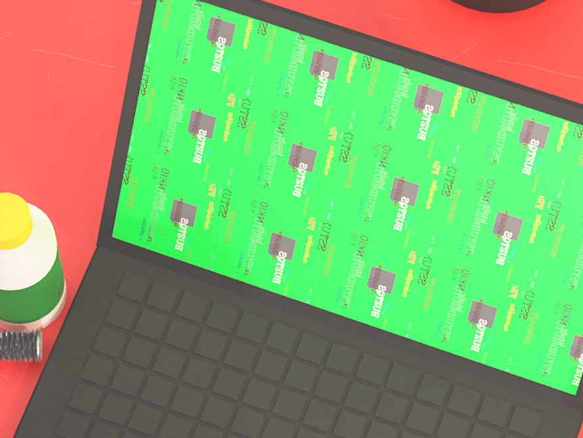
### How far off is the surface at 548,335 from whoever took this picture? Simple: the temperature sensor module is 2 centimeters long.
151 centimeters

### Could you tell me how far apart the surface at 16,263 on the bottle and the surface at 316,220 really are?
18 centimeters

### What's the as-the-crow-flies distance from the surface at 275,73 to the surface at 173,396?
20 centimeters

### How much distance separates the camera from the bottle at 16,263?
149 centimeters

